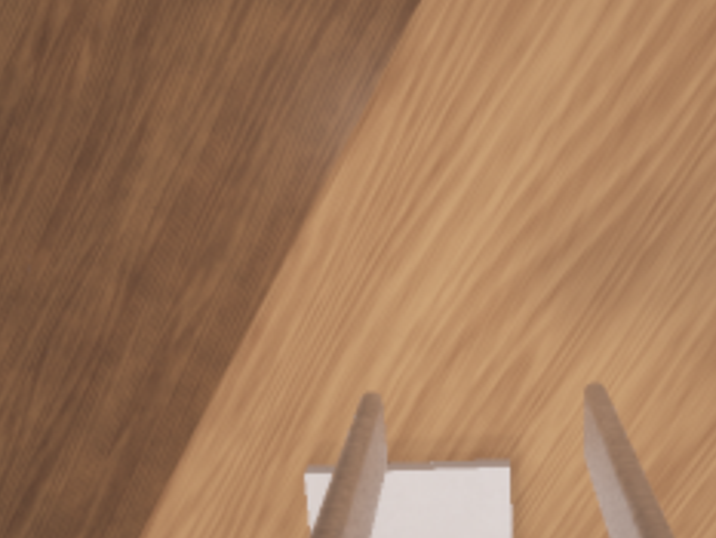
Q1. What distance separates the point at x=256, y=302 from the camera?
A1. 91.7 centimeters

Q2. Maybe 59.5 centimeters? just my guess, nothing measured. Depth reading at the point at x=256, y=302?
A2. 91.7 centimeters

